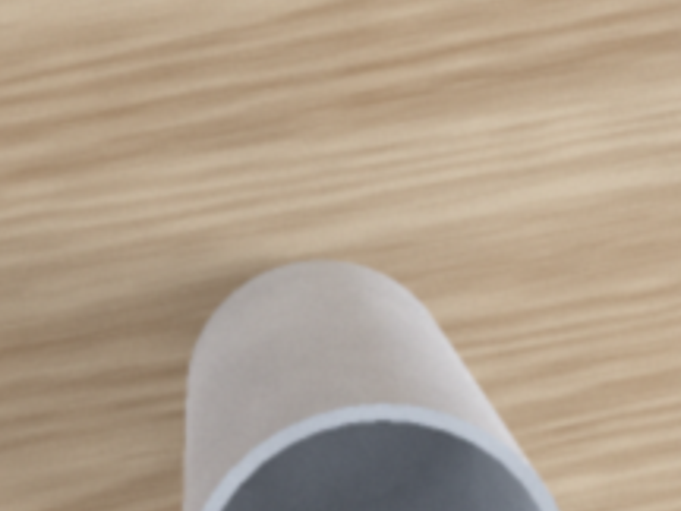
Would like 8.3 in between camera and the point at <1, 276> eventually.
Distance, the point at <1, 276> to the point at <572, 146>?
6.3 in.

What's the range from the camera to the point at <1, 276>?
12.6 in.

